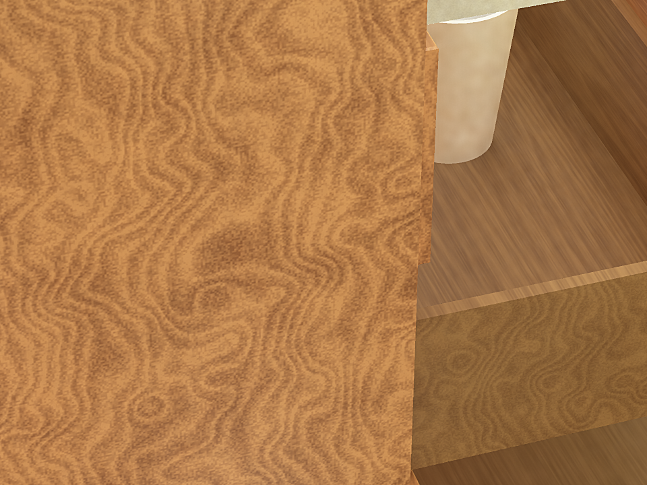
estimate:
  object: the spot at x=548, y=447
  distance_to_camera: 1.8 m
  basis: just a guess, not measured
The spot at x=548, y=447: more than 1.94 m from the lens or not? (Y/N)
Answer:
N.
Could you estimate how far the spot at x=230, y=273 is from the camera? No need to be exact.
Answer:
The camera is separated from the spot at x=230, y=273 by 1.03 m.
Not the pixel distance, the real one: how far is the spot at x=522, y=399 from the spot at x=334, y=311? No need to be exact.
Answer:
A straight line from the spot at x=522, y=399 to the spot at x=334, y=311 would be 0.15 m long.
